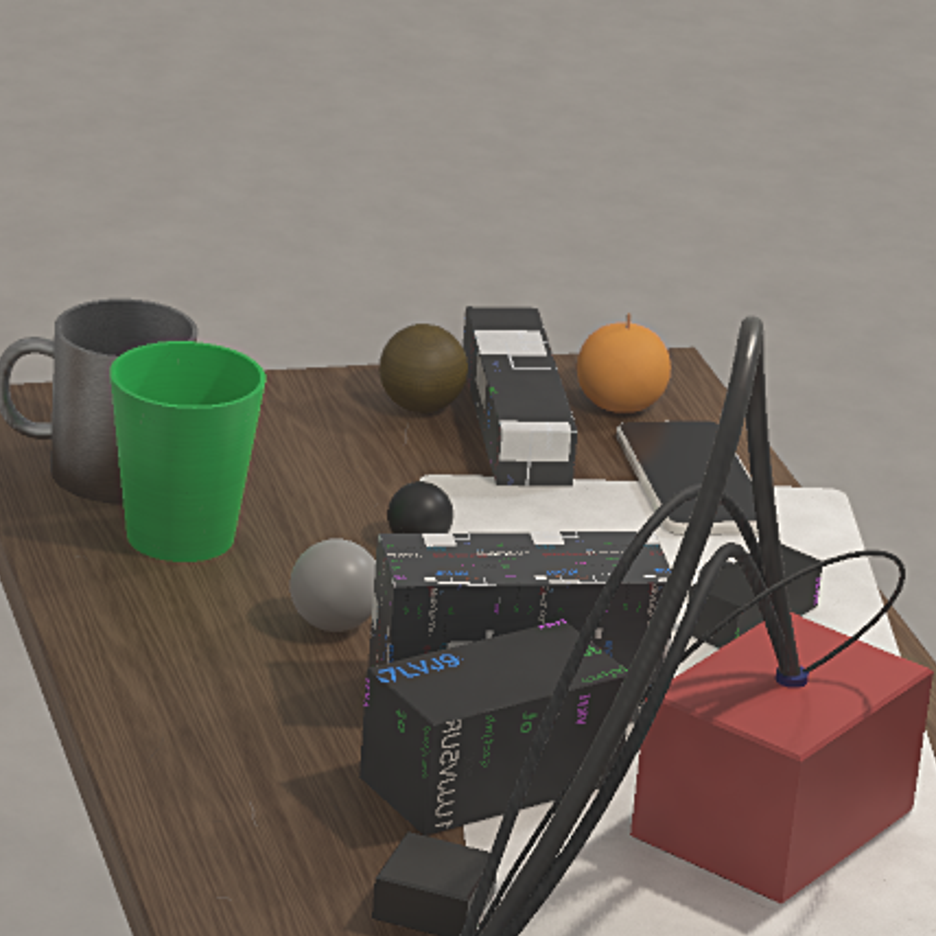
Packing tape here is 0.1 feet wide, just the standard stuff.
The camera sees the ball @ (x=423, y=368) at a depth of 8 feet.
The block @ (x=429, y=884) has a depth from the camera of 7 feet.
